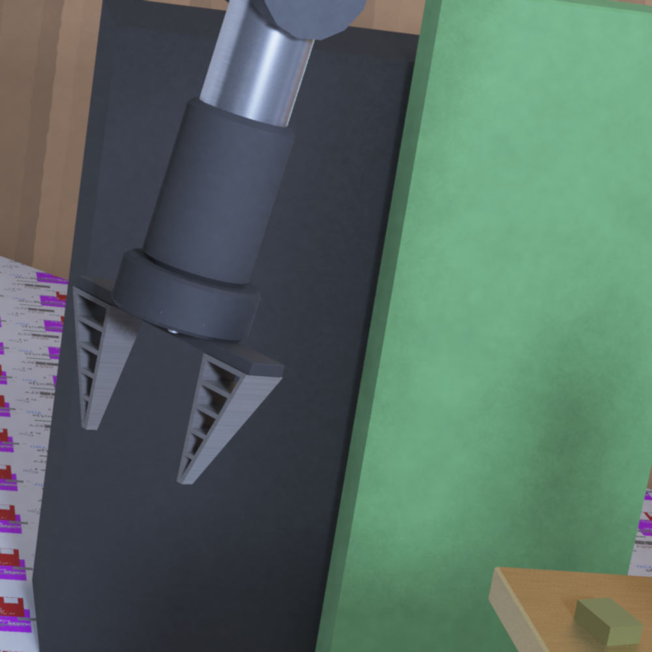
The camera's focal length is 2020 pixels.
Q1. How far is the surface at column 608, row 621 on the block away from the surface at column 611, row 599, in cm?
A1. Roughly 4 centimetres.

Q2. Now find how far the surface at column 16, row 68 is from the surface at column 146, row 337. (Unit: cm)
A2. Roughly 202 centimetres.

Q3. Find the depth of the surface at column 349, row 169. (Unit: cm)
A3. Roughly 276 centimetres.

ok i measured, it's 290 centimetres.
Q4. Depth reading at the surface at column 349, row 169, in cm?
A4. 290 centimetres.

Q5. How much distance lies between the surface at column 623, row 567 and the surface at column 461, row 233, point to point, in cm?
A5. Roughly 60 centimetres.

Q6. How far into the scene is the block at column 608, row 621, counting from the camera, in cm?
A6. Roughly 143 centimetres.

